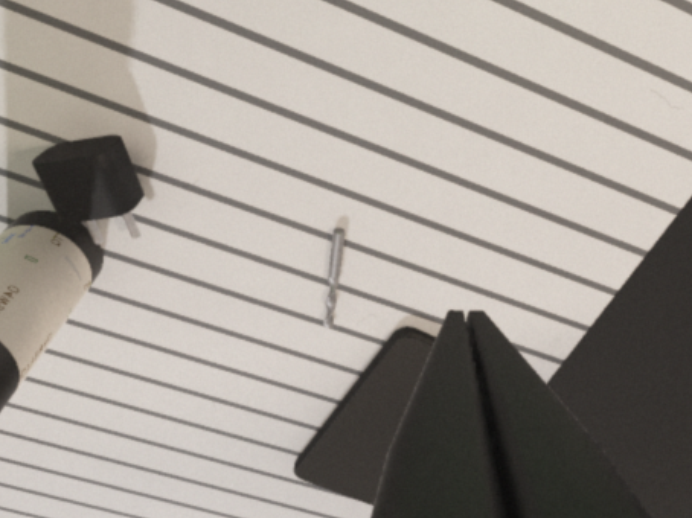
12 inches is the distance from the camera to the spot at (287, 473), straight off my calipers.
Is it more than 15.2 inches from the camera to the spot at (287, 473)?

no

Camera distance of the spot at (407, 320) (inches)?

9.7

